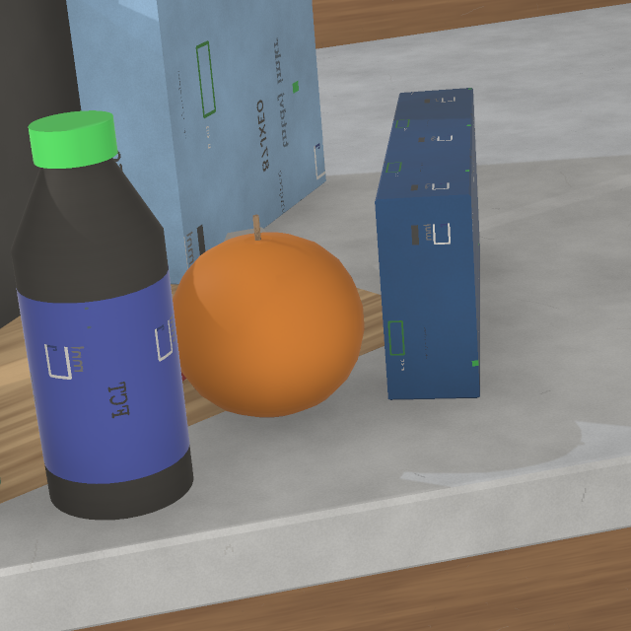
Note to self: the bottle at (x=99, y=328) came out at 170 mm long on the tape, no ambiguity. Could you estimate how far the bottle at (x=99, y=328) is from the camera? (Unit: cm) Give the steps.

Physical size = 17.0 cm (from the question)
Opposite edges: (70, 113), (122, 518)
Size in the image = √((122 − 70)² + (518 − 113)²) = 408 px
Focal length ≈ 1460 px
Depth = focal length × physical size / size in the image = 1460 × 17.0 / 408 = 60.8 cm
